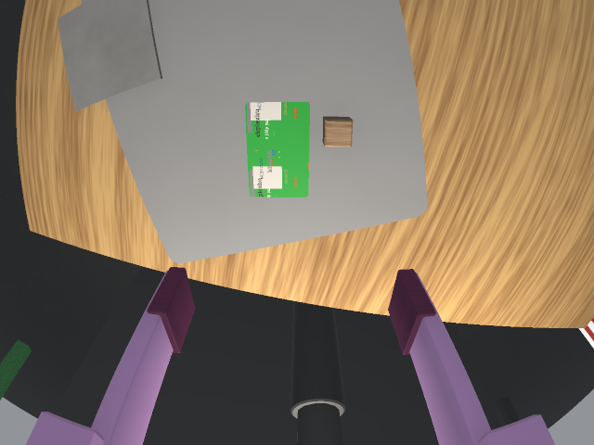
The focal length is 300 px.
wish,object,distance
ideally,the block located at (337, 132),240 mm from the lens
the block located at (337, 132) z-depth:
227 mm
